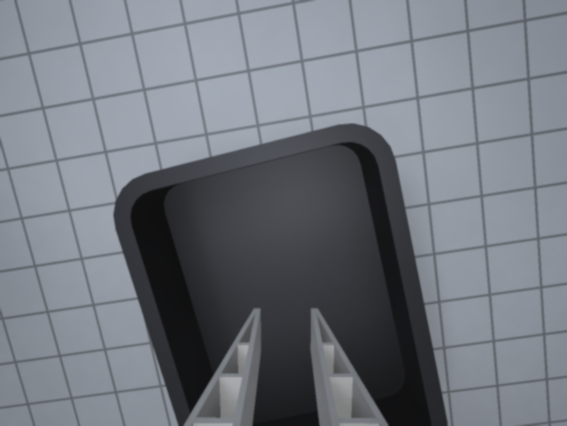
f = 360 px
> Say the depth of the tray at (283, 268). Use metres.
~0.21 meters
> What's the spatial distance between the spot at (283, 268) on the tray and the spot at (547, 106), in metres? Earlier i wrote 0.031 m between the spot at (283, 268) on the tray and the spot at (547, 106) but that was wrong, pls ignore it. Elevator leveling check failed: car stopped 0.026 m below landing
~0.17 meters
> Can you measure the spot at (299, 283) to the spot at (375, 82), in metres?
~0.12 meters
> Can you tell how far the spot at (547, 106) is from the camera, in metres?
~0.194 meters
